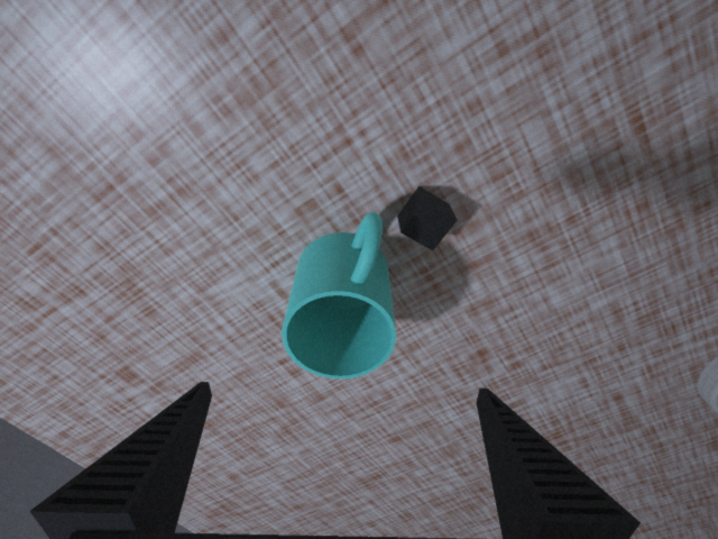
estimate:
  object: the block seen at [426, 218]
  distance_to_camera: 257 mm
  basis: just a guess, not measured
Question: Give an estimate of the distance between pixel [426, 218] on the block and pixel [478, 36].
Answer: approx. 112 mm

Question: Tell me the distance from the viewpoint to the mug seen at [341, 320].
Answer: approx. 336 mm

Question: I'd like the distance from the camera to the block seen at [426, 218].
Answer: approx. 278 mm

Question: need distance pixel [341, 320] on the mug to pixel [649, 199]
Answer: approx. 247 mm

